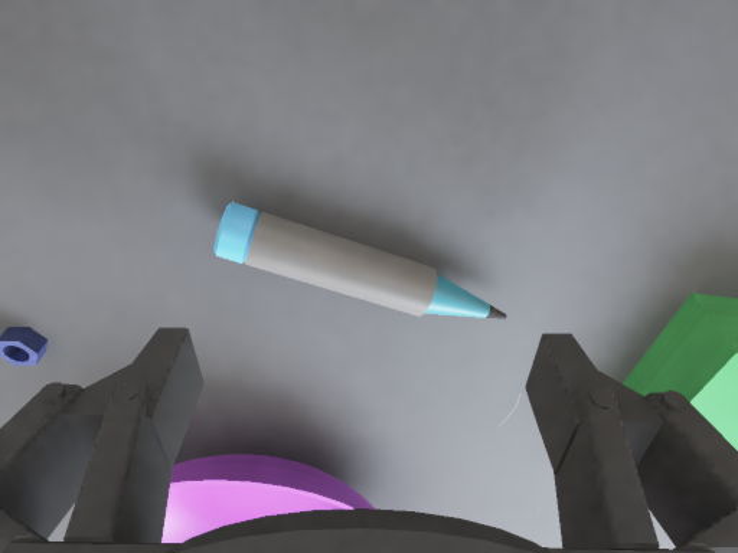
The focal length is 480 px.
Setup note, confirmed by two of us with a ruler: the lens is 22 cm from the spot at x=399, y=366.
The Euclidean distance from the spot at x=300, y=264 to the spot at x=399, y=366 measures 8 cm.
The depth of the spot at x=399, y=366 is 22 cm.
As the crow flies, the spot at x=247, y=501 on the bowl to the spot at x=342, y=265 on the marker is 21 cm.
